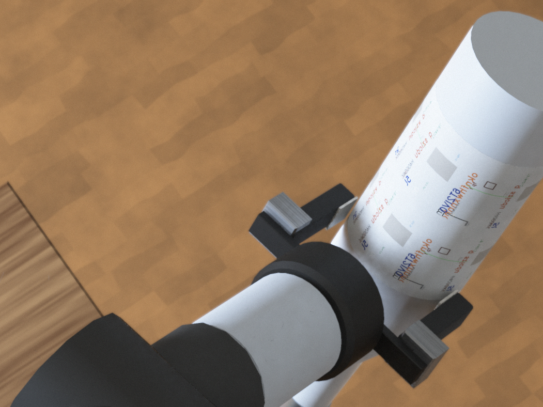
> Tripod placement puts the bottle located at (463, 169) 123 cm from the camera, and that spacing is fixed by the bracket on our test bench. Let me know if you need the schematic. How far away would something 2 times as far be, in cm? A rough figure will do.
246
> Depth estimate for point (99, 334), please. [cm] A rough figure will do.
111
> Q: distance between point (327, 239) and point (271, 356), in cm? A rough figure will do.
140
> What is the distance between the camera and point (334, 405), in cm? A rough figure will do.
250
